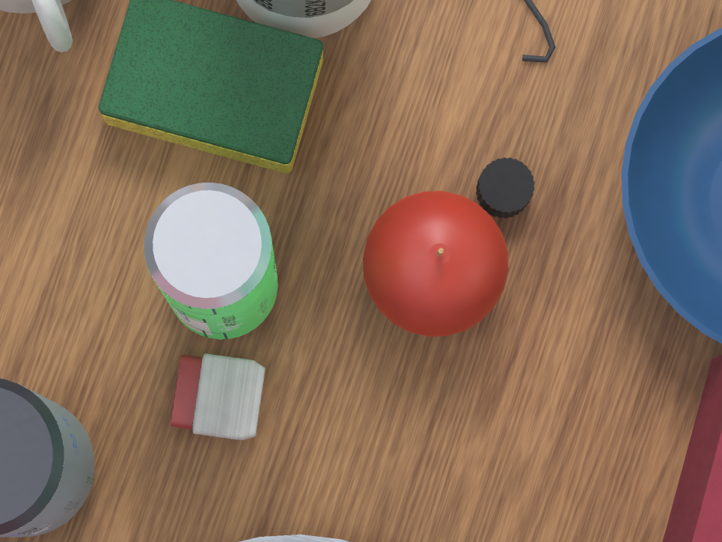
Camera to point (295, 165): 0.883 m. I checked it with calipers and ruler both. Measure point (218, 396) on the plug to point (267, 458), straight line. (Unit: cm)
3.6cm

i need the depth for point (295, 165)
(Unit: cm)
88.3cm

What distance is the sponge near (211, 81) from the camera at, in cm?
85.9cm

